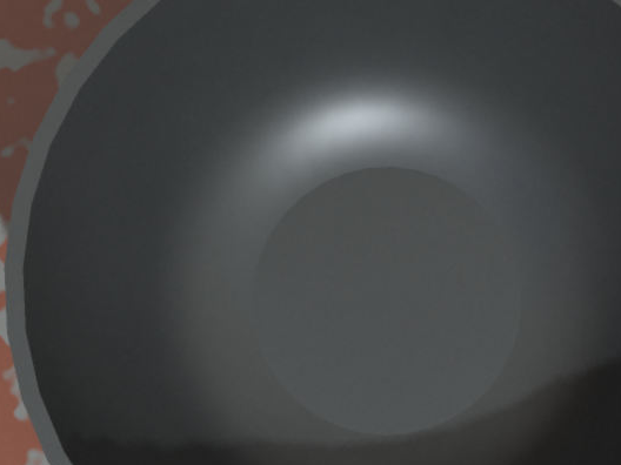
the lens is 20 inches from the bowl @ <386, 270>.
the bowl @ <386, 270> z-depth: 20 inches
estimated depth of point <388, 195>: 20.1 inches
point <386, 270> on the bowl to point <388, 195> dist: 0.5 inches
